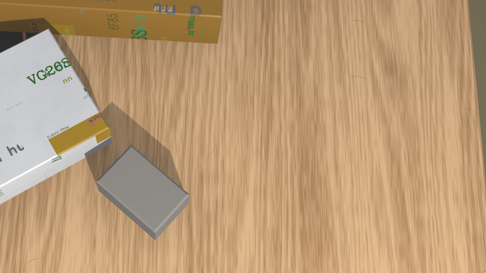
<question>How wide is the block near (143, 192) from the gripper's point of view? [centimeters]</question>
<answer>Roughly 3 cm.</answer>
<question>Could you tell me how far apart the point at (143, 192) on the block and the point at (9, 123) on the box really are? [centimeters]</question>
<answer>Looks like 8.1 cm.</answer>
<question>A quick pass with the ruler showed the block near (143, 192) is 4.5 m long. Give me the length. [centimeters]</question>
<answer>I think there's been a mix-up: it looks like 4.5 cm, not 4.5 m.</answer>
